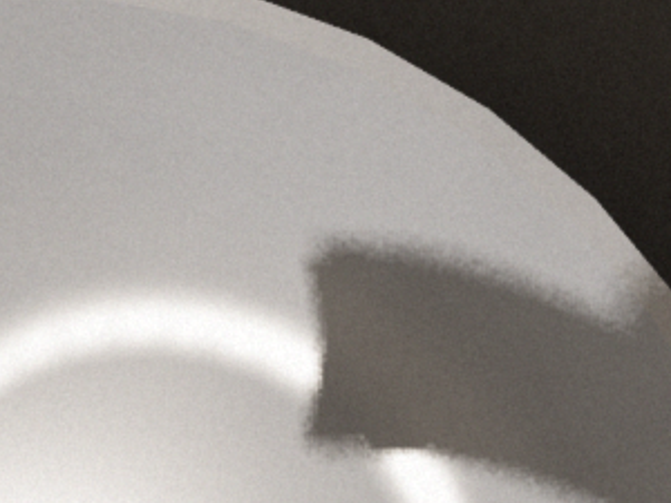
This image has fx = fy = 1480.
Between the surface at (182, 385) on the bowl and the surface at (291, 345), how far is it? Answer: I'd say 0.014 m.
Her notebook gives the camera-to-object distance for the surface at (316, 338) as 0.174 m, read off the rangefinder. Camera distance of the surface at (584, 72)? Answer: It's 0.17 m away.
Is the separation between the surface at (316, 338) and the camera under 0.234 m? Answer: Yes.
